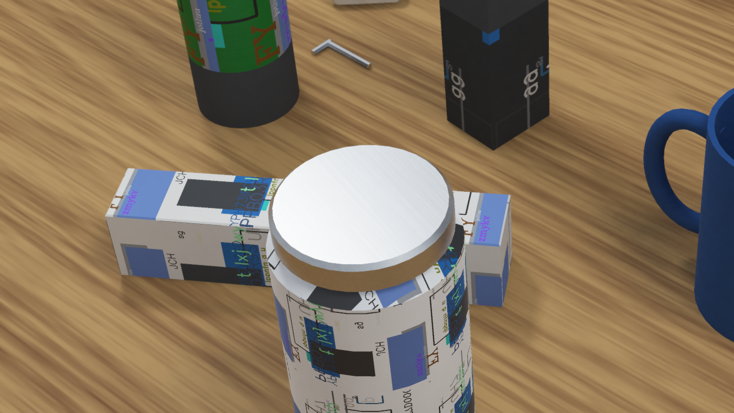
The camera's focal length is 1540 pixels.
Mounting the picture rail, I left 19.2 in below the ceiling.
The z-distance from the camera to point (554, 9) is 37 in.
